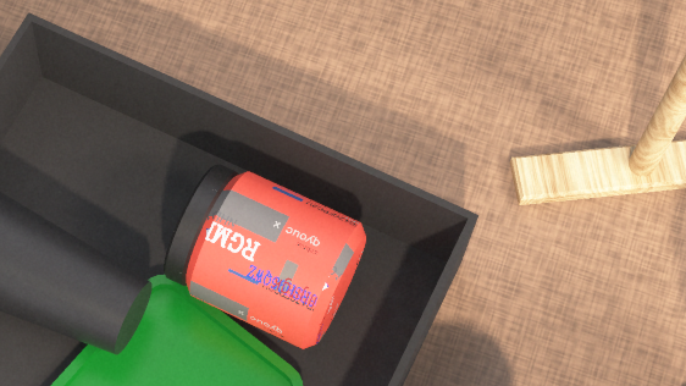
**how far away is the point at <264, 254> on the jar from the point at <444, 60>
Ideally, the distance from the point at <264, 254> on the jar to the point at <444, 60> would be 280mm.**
226mm

